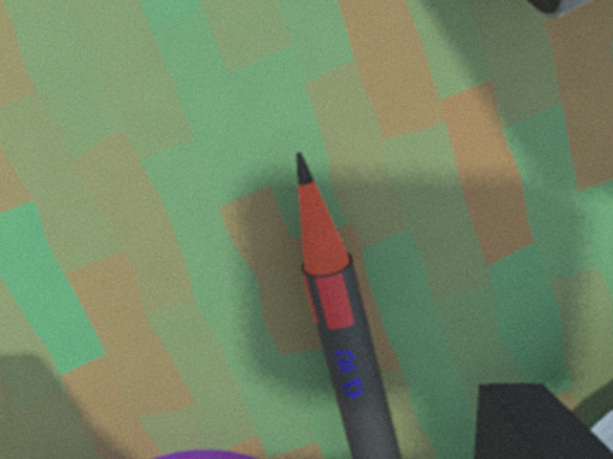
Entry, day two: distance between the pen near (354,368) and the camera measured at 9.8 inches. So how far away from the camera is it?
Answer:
The depth is 9.8 inches.
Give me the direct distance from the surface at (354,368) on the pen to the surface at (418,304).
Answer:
Straight line: 1.1 inches.
